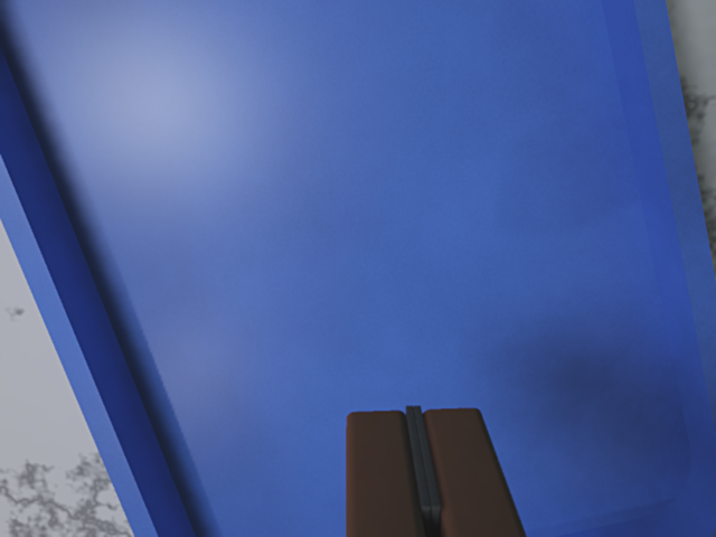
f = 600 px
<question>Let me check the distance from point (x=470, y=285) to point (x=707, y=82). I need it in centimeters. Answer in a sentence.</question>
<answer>Measured point to point, point (x=470, y=285) and point (x=707, y=82) are 9.5 centimetres apart.</answer>
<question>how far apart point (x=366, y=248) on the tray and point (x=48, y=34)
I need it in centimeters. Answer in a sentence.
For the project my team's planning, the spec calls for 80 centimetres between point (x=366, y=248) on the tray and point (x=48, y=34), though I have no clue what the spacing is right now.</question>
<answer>A straight line from point (x=366, y=248) on the tray to point (x=48, y=34) would be 12 centimetres long.</answer>
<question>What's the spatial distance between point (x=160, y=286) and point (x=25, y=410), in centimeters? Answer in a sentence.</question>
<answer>Measured point to point, point (x=160, y=286) and point (x=25, y=410) are 7.3 centimetres apart.</answer>
